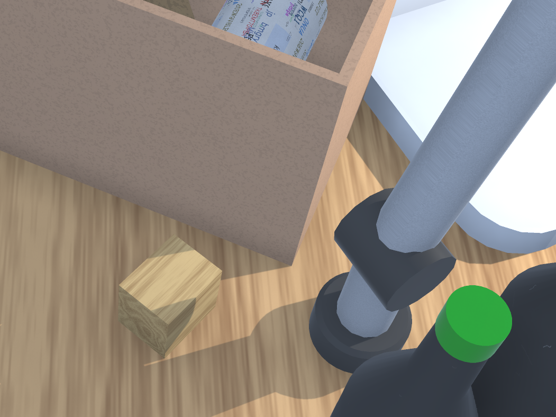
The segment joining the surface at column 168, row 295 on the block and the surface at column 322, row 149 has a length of 15.3 cm.
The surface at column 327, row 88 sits 60.3 cm from the camera.
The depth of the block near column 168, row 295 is 68.1 cm.
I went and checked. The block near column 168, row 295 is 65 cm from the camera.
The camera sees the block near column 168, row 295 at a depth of 65 cm.
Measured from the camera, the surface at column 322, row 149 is 62.1 cm away.
